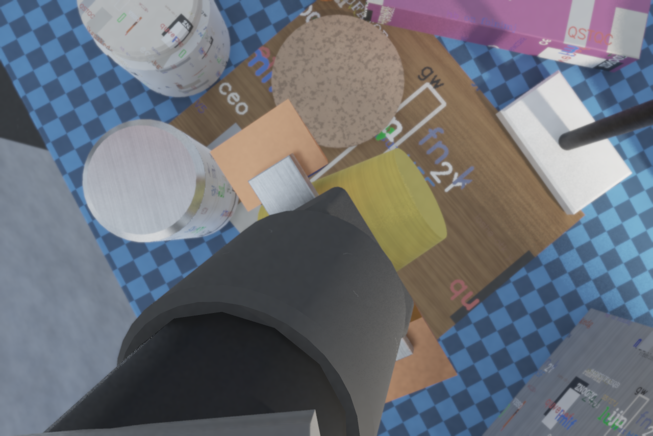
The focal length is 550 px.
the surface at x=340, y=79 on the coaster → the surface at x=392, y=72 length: 40 mm
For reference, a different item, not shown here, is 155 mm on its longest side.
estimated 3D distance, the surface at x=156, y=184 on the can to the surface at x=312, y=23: 192 mm
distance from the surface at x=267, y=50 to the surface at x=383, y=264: 277 mm
